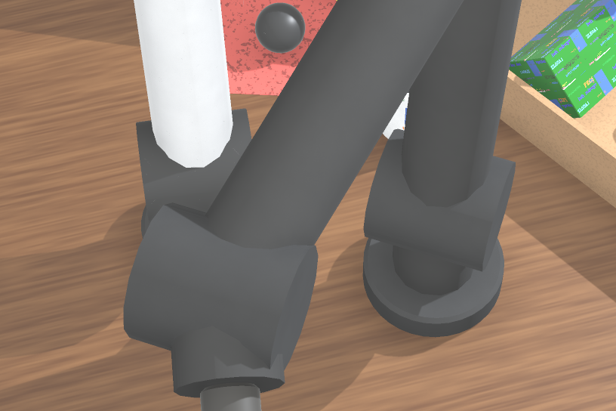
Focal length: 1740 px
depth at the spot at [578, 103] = 1.72 m.
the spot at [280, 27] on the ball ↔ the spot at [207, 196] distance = 0.29 m.
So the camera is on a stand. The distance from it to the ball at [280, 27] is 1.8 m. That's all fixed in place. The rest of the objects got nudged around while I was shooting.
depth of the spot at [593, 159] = 1.71 m.
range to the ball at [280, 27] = 1.8 m.
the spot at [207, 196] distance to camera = 1.58 m.
